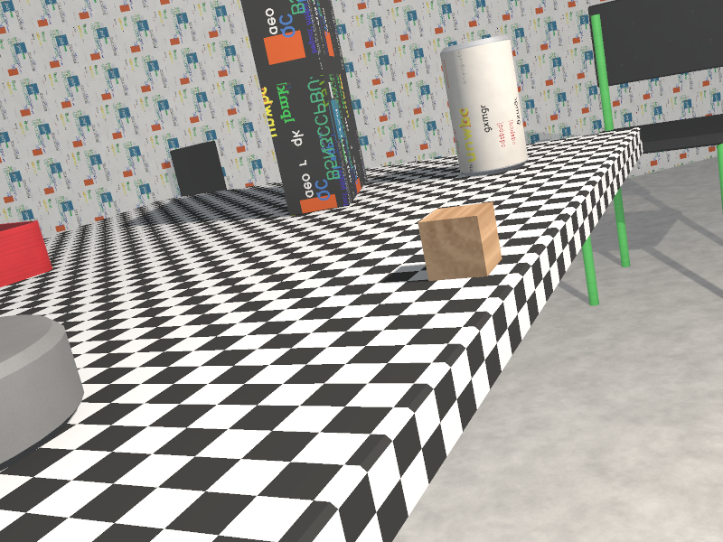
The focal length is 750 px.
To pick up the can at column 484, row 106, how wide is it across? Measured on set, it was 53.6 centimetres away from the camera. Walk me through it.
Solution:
Depth = 53.6 cm, as given
Edge pixels: (450, 112), (519, 100)
Size in pixels = sqrt((519 - 450)**2 + (112 - 100)**2) = 70 px
True size = depth * size in pixels / focal length = 53.6 * 70 / 750 = 5.0 cm
